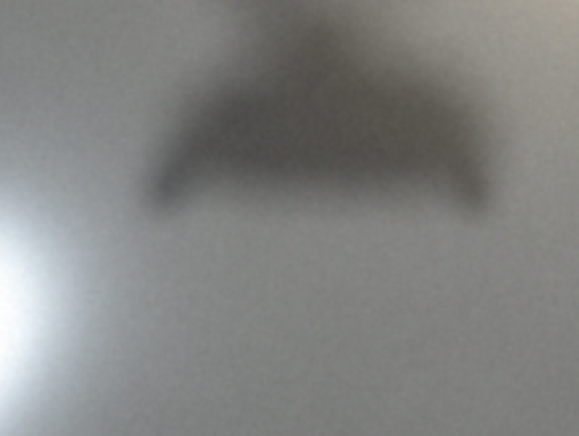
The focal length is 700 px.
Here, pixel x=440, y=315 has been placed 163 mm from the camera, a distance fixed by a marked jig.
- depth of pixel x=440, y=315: 163 mm
